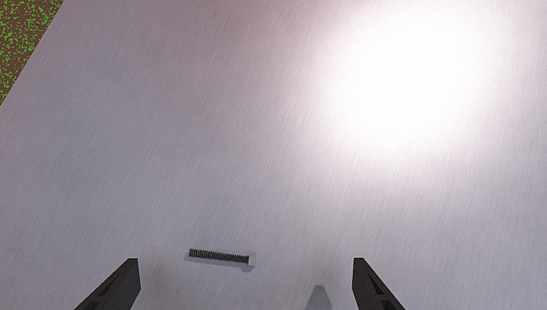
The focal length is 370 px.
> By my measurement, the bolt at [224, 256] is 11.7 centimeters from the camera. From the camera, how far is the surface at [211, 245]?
The distance from the camera to the surface at [211, 245] is 12.1 centimeters.
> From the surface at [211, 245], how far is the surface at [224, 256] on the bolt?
A string stretched from the surface at [224, 256] on the bolt to the surface at [211, 245] would measure 0.7 centimeters.
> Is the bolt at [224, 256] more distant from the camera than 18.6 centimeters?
No
